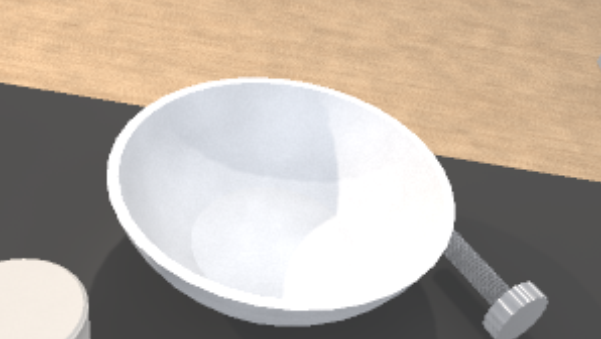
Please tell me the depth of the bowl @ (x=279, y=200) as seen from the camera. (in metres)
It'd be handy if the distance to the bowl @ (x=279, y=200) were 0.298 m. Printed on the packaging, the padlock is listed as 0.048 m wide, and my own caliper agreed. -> 0.234 m
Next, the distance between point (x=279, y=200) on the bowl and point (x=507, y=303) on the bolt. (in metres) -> 0.08 m
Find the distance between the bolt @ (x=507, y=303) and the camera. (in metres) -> 0.198 m
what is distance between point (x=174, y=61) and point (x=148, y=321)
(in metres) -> 1.313 m
